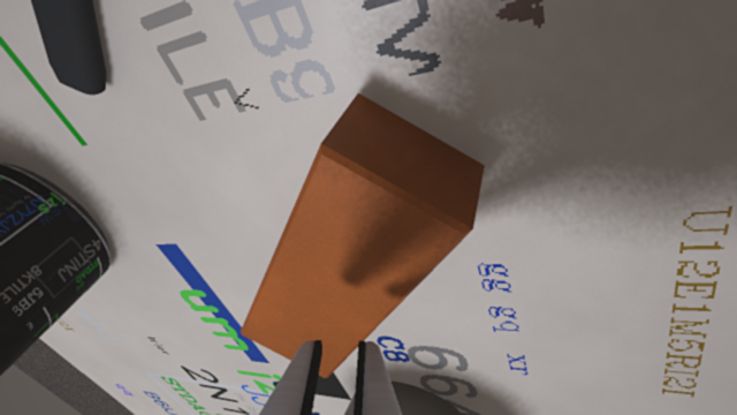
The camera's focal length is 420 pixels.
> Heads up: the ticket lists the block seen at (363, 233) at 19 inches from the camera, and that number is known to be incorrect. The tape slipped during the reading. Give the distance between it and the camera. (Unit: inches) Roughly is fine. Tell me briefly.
About 4 inches from the camera.
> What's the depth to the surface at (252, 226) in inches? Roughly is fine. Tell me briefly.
Estimated at 6 inches.
